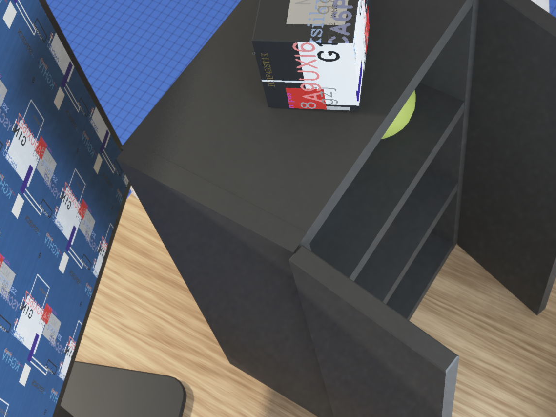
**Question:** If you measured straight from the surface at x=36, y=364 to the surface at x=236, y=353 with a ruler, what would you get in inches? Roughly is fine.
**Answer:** Approximately 9 inches.

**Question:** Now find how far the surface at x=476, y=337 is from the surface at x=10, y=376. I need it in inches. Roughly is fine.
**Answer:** roughly 21 inches

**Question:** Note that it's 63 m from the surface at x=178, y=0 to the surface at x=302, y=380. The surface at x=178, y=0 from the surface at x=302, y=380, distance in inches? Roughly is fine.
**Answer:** I think there's been a mix-up: it looks like 63 inches, not 63 m.

